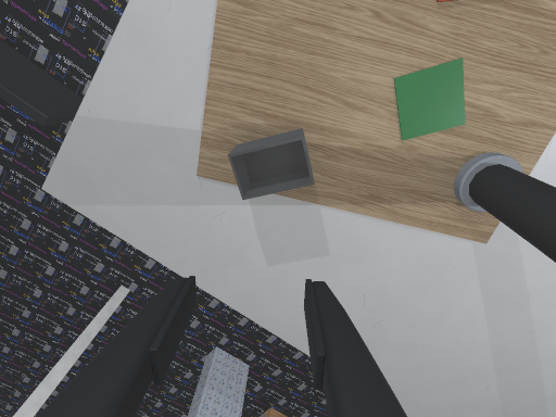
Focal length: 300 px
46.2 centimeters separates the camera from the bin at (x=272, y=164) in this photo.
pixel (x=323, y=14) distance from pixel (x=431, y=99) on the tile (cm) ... 18.6
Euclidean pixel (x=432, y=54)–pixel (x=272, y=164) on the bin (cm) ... 26.2
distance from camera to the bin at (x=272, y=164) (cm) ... 46.2
